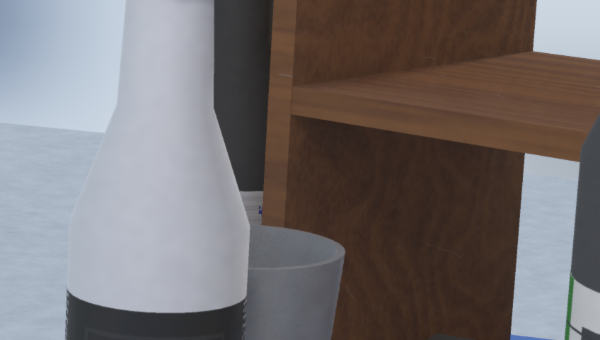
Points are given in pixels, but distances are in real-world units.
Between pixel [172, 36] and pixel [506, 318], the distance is 412 millimetres.
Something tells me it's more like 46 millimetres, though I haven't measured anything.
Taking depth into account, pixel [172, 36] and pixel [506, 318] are 412 millimetres apart.
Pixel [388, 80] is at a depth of 848 millimetres.
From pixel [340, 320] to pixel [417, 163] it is 84 millimetres.
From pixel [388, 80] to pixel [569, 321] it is 297 millimetres.
